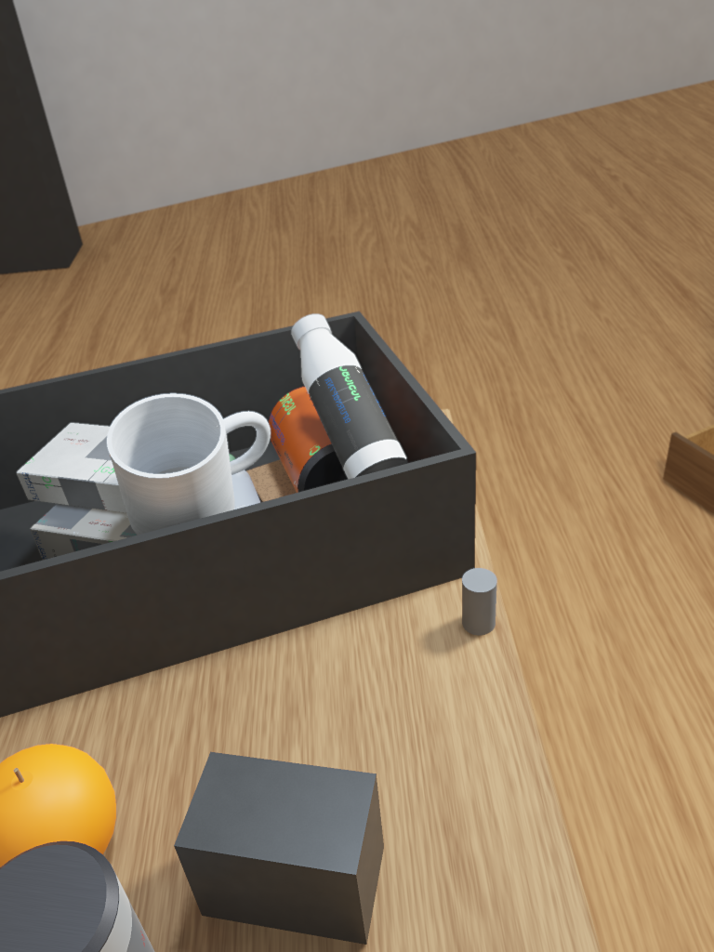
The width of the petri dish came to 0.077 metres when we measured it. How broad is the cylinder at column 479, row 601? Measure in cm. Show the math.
Depth ≈ 58.5 cm
Opposite edges: (462, 601), (495, 601)
Size in the image = 495 − 462 = 33 px
Focal length ≈ 810 px
True size = depth × size in the image / focal length = 58.5 × 33 / 810 = 2.4 cm
